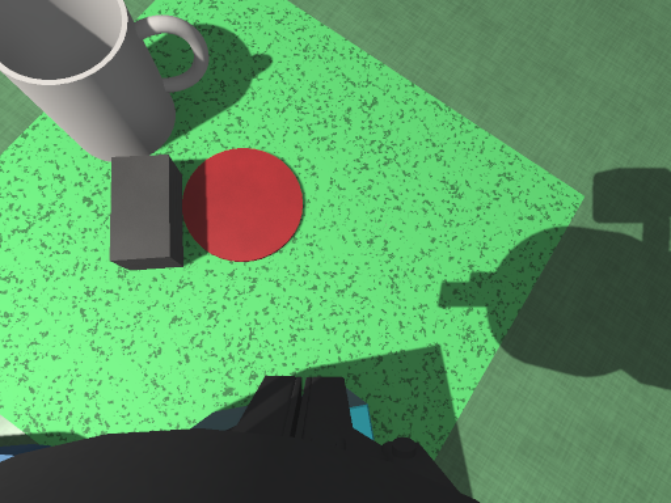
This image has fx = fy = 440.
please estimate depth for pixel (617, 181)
Roughly 356 mm.

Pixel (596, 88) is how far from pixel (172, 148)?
The distance is about 354 mm.

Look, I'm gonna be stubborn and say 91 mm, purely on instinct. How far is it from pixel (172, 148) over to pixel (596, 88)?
About 354 mm.

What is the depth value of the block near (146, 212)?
Roughly 282 mm from the viewpoint.

